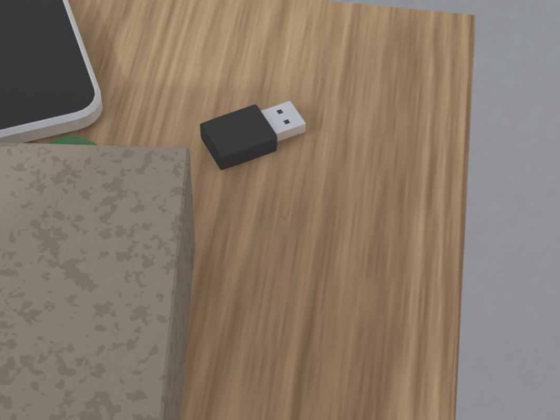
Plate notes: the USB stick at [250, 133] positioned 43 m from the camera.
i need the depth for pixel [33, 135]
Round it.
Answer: About 43 cm.
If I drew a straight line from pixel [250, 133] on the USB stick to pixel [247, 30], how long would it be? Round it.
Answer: About 6 cm.
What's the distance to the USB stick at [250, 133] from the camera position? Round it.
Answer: About 43 cm, going by the photo. Is 43 m a typo?
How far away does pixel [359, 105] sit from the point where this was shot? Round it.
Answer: About 45 cm.
